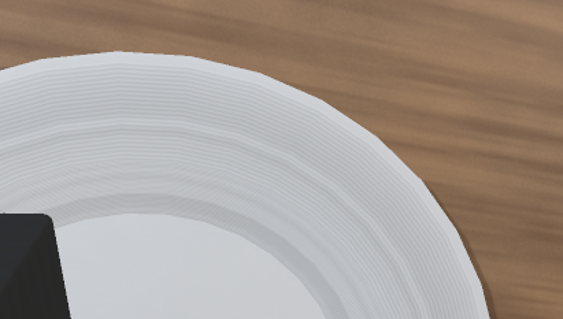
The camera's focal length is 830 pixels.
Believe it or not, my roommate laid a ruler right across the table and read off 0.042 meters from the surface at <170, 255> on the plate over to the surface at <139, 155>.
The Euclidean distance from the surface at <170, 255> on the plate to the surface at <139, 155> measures 0.042 meters.
